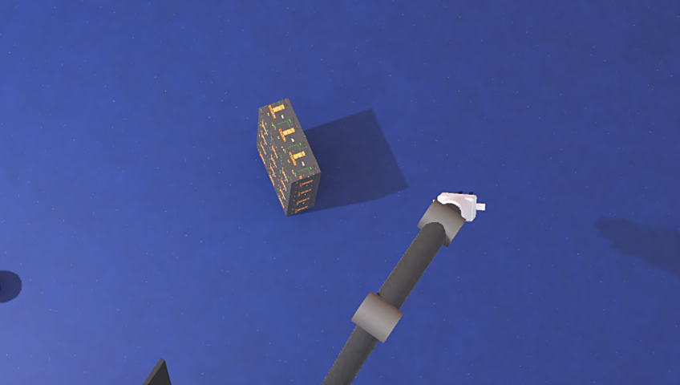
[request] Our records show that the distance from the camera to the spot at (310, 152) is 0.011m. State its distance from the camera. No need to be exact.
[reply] 0.011m can't be right. It looks like about 2.2m.
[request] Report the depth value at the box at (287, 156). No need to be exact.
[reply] 2.2m
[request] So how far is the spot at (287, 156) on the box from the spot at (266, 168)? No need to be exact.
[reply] 0.2m
